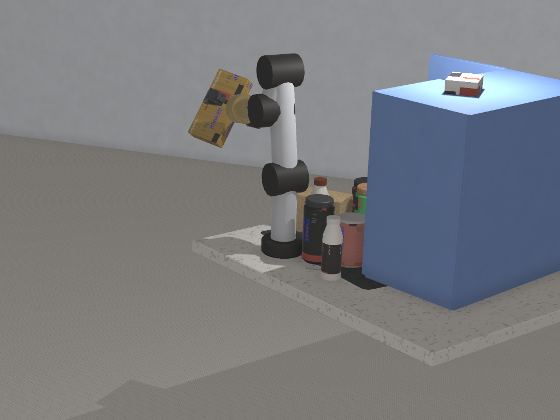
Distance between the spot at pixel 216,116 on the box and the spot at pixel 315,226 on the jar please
0.44m
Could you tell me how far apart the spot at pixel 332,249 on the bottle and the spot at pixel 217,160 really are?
3.28m
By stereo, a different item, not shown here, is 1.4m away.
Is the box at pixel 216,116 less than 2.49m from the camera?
no
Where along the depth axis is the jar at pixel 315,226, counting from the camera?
2.8m
